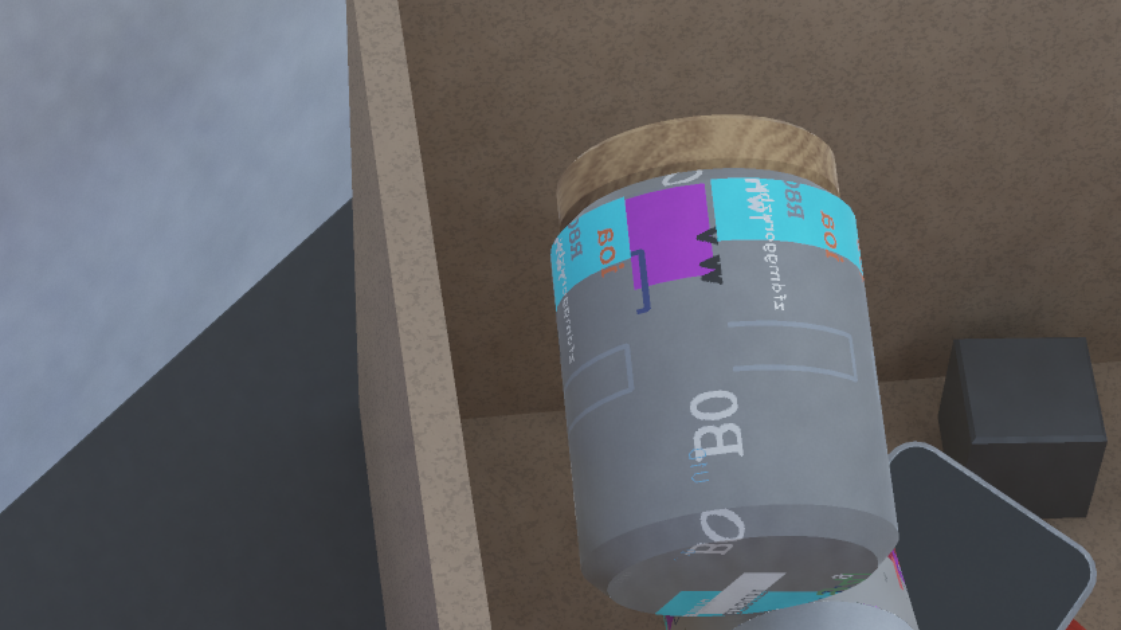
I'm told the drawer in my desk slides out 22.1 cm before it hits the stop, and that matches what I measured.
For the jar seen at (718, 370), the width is 7.8 cm.
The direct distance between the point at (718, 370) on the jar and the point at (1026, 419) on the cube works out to 26.4 cm.
